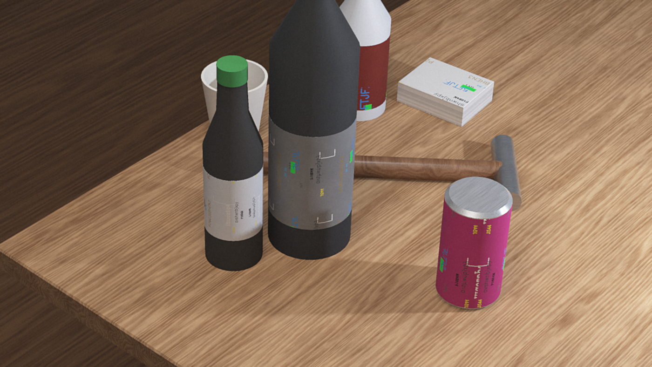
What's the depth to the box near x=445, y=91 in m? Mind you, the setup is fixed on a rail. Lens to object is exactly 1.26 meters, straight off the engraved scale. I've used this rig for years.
1.26

